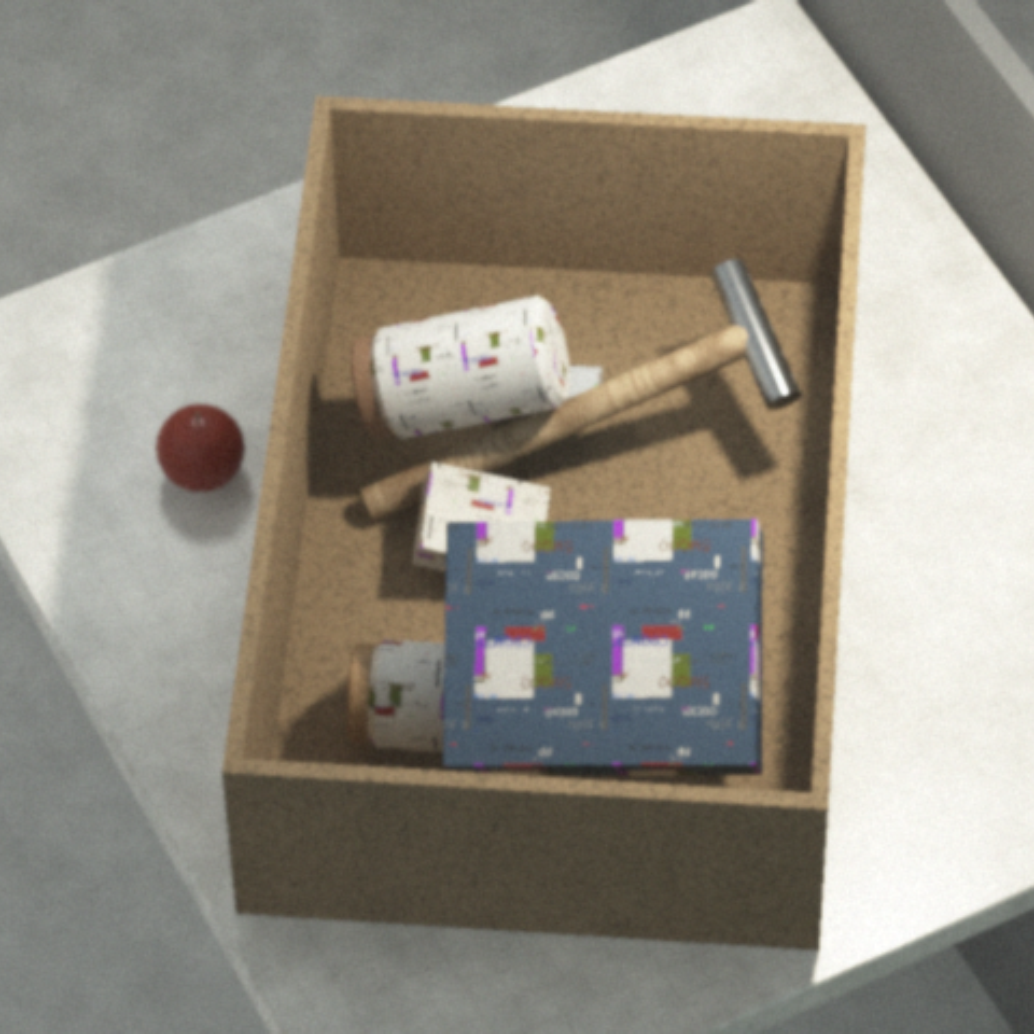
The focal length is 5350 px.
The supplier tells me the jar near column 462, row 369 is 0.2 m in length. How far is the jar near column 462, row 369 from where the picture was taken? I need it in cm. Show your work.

Physical size = 20.0 cm (your figure)
Edges: (354, 390), (565, 348)
Size in the image = sqrt((565 - 354)^2 + (390 - 348)^2) = 215 px
Distance = focal length * physical size / size in the image = 5350 * 20.0 / 215 = 497.7 cm
